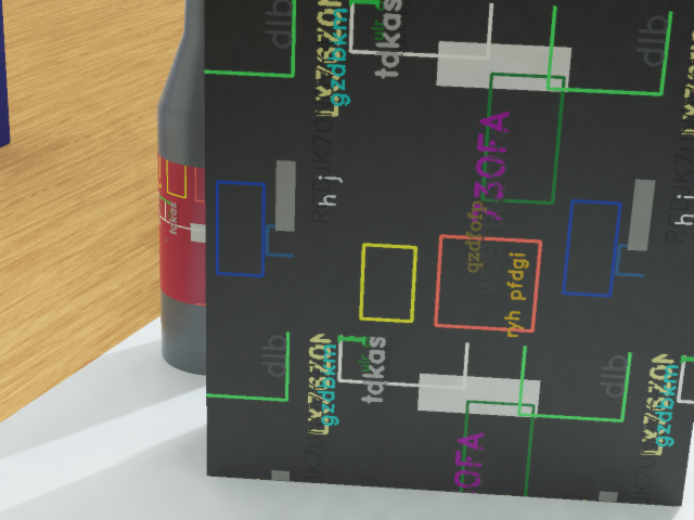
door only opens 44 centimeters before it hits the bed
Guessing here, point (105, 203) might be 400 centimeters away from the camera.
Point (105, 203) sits 305 centimeters from the camera.
